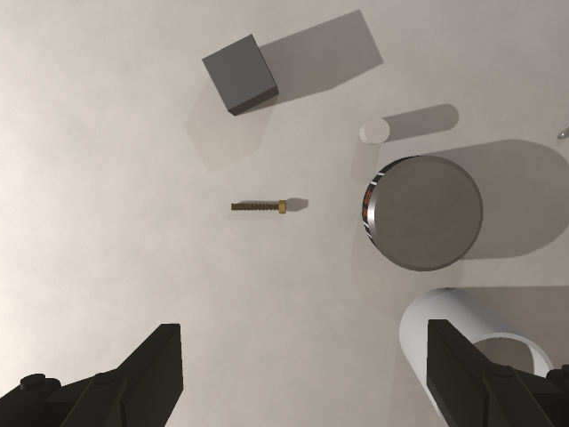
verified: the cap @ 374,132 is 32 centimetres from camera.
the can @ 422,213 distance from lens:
32 centimetres.
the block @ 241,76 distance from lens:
31 centimetres.
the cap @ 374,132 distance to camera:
32 centimetres.
